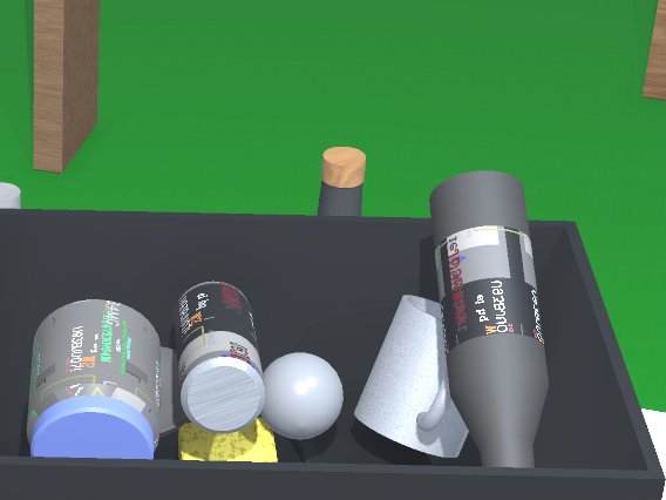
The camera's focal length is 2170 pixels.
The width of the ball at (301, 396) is 0.05 m.
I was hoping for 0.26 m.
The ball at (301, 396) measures 0.05 m across.
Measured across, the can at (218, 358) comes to 0.05 m.
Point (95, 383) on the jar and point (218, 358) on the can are 0.08 m apart.
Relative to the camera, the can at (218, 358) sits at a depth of 1.35 m.
